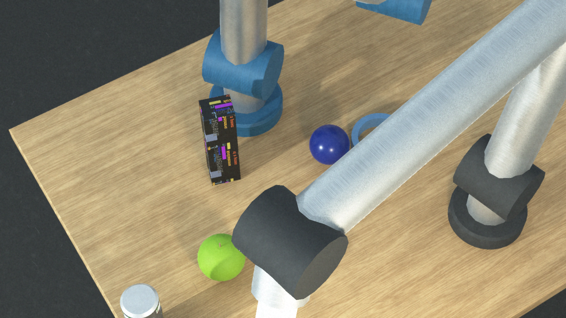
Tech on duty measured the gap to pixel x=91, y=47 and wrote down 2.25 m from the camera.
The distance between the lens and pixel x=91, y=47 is 2.25 m.
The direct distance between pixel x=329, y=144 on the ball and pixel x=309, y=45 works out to 0.21 m.
